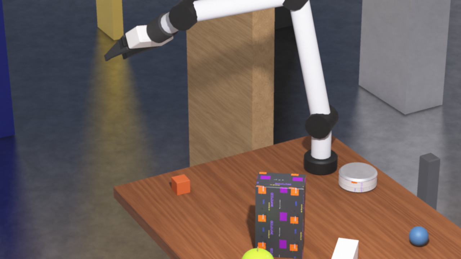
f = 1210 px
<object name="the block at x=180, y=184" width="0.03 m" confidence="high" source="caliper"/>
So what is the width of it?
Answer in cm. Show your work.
Real size = 3.0 cm, as given
No estimate is needed, so the answer is 3.0 cm.
